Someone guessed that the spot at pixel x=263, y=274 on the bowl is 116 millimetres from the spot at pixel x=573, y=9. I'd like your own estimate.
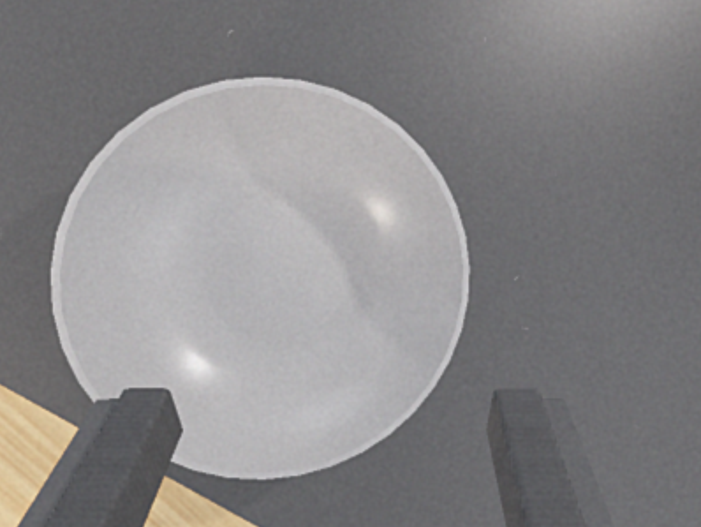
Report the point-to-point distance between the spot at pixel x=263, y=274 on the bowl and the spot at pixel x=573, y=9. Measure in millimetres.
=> 225
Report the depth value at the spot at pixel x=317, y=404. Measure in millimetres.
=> 250
